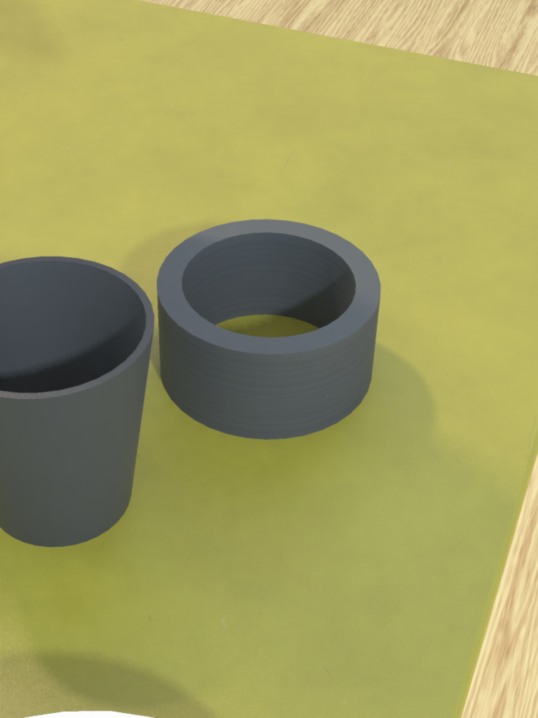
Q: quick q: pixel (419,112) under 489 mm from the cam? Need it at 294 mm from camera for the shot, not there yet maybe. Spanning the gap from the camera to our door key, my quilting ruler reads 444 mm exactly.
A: No.
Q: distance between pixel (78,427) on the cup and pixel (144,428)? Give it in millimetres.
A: 103 mm.
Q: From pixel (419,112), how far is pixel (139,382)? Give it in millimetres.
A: 374 mm.
